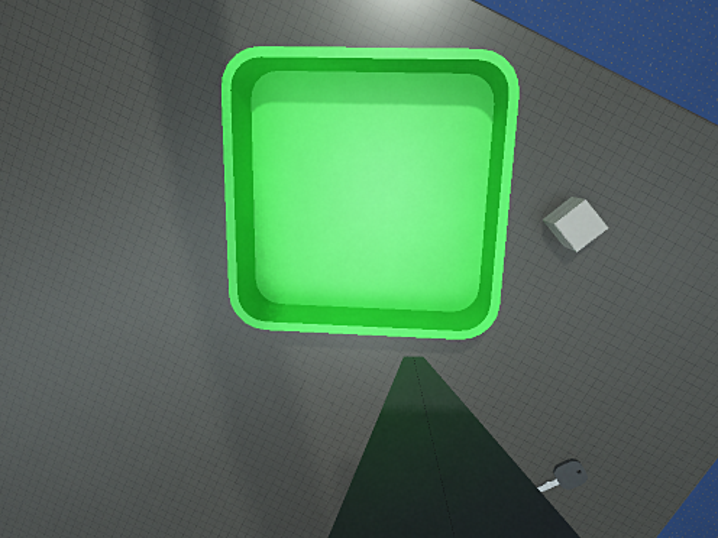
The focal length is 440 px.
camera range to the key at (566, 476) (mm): 395
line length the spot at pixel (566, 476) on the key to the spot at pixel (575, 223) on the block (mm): 234
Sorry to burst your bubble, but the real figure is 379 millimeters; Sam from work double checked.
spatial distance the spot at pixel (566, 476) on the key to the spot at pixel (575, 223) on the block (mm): 379
